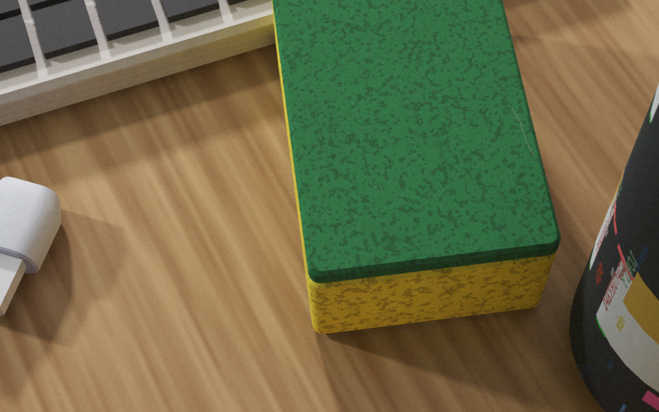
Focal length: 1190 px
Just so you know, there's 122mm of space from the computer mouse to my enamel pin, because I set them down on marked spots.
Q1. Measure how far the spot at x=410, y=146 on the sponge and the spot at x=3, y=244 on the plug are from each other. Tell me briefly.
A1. About 114mm apart.

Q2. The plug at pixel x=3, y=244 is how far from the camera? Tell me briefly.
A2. It's about 323mm away.

